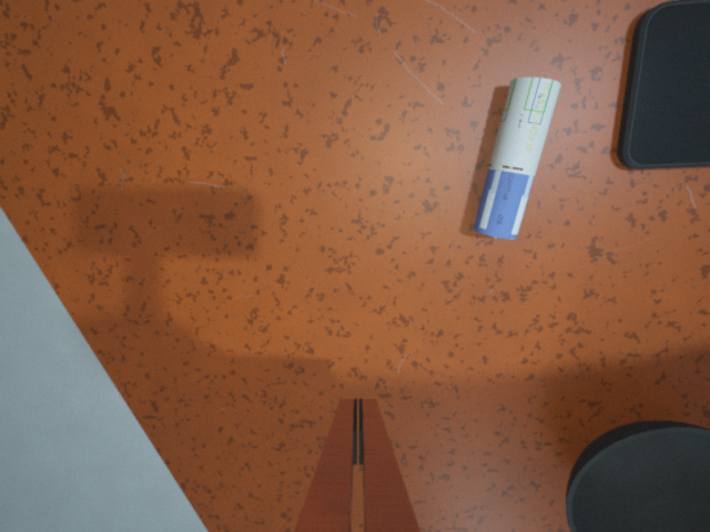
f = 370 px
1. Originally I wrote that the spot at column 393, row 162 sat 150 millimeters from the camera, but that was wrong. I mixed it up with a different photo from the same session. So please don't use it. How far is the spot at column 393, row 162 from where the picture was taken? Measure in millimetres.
191
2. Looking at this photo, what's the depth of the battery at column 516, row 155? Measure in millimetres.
165
